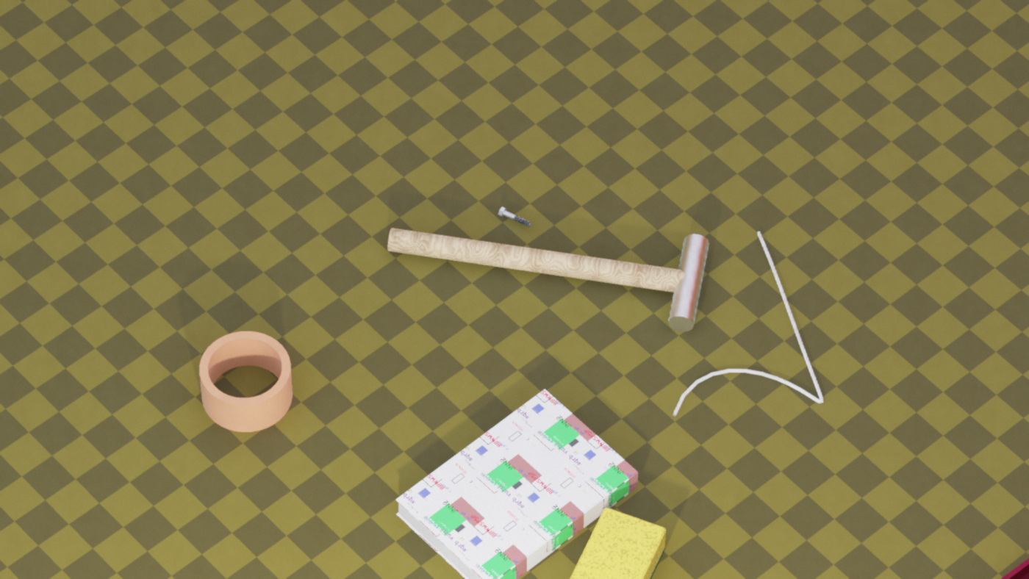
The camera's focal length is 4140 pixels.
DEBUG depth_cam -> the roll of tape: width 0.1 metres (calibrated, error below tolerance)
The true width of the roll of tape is 0.1 metres.
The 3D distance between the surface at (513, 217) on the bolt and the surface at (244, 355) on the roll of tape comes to 0.4 metres.
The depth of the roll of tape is 4.7 metres.
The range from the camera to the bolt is 4.8 metres.
